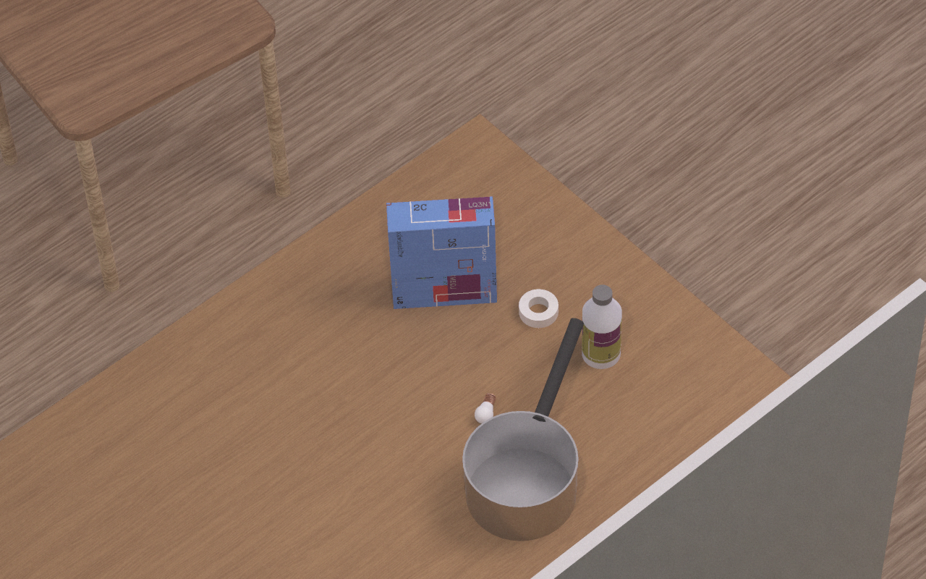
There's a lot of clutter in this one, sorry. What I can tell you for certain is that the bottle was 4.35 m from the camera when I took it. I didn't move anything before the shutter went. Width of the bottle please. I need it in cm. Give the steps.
Depth = 435.0 cm (from the question)
Edges: (583, 326), (621, 327)
Size in pixels = sqrt((621 - 583)^2 + (327 - 326)^2) = 38 px
Focal length: about 2870 px
Real size = depth * size in pixels / focal length = 435.0 * 38 / 2870 = 5.8 cm
